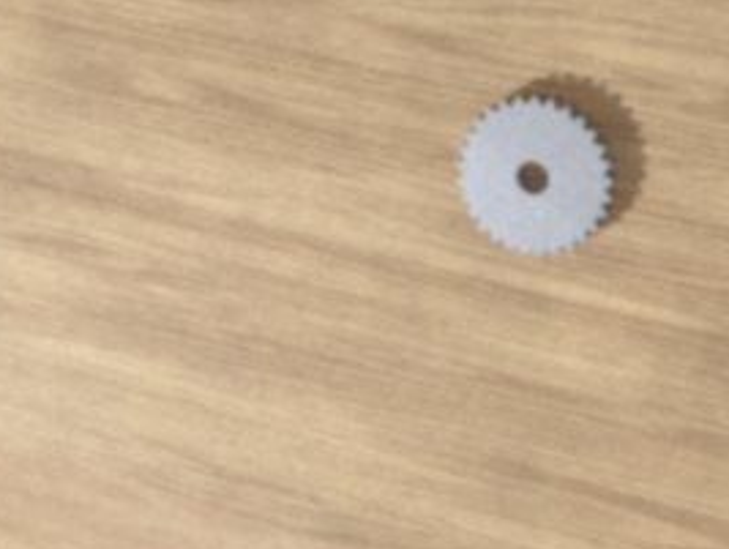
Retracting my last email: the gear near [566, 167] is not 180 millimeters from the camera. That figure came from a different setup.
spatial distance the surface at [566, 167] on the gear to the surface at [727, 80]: 54 millimeters
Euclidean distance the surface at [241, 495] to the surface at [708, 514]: 171 millimeters
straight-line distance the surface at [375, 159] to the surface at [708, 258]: 111 millimeters
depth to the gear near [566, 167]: 510 millimeters
